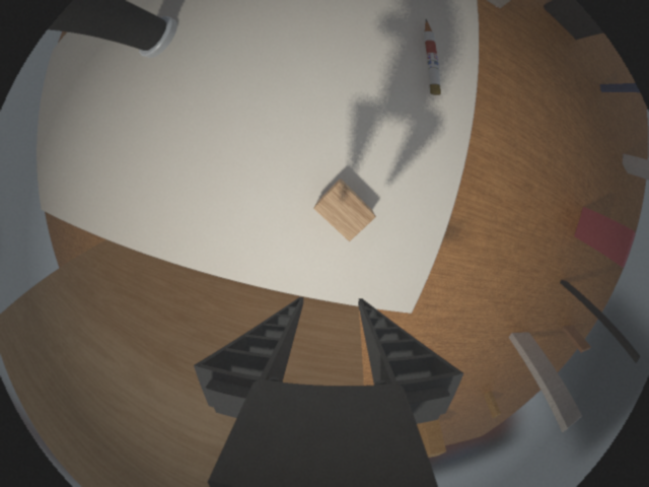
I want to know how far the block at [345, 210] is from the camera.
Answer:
26.7 centimetres.
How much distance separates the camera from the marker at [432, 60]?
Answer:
19.4 centimetres.
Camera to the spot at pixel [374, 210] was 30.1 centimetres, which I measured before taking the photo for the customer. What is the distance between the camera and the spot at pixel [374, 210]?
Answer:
30.1 centimetres.
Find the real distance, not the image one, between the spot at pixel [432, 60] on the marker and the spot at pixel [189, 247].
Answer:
49.7 centimetres.
